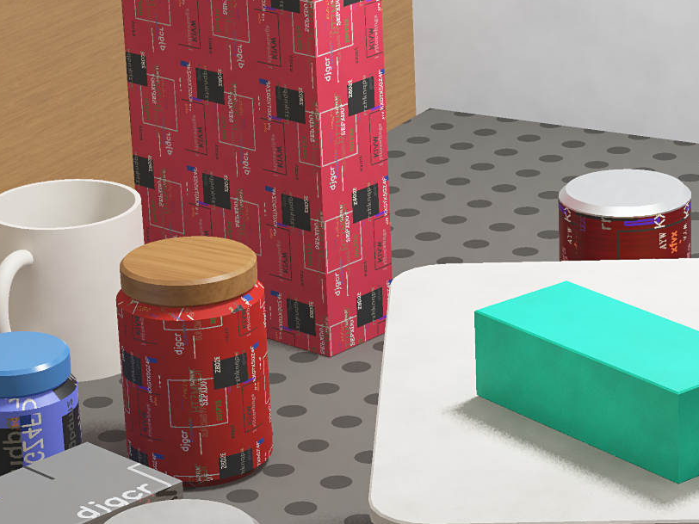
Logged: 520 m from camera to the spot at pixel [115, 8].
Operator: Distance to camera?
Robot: About 518 cm, going by the photo. Is 520 m a typo?
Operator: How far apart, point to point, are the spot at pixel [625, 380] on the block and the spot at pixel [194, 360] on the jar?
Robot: about 36 cm
